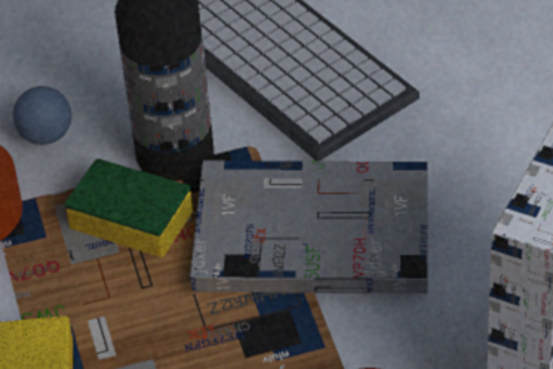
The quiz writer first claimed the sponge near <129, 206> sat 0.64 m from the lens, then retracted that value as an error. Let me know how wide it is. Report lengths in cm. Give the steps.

Depth ≈ 190.7 cm
Opposite edges: (117, 243), (139, 171)
Size in the image = √((139 - 117)² + (243 - 171)²) = 75 px
Focal length ≈ 2070 px
Actual size = depth × size in the image / focal length = 190.7 × 75 / 2070 = 6.9 cm
